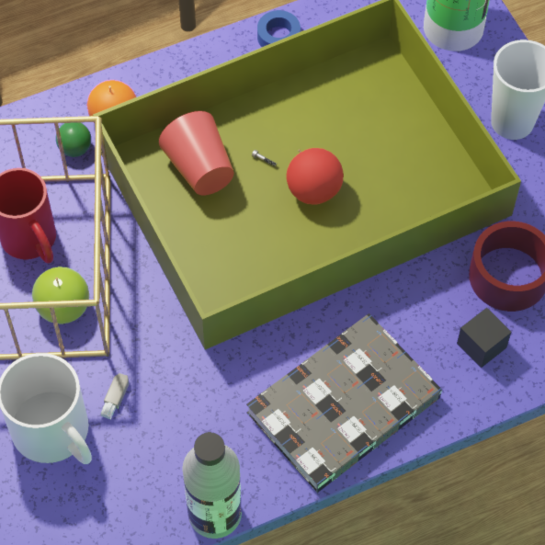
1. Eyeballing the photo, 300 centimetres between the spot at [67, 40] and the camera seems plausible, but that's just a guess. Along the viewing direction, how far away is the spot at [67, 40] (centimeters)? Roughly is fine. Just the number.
284
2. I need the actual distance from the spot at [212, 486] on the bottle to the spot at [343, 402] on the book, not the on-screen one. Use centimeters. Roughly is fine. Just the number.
23
